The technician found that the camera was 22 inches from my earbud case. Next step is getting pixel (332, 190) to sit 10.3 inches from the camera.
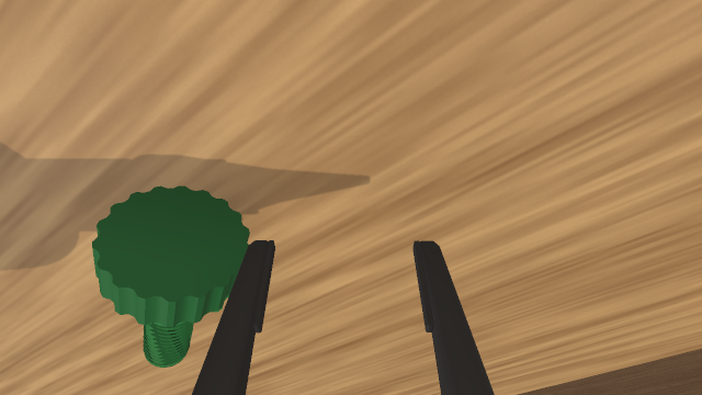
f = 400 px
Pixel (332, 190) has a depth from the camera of 6 inches.
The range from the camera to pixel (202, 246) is 5.3 inches.
